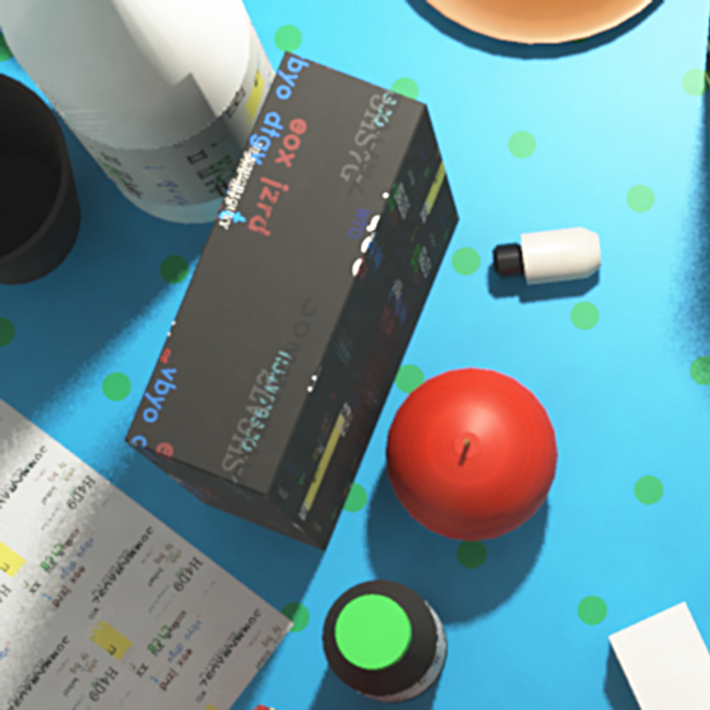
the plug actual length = 0.05 m.
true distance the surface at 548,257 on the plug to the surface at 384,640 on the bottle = 0.21 m.
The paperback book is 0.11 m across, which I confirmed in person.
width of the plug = 0.02 m.
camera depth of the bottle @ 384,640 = 1.3 m.
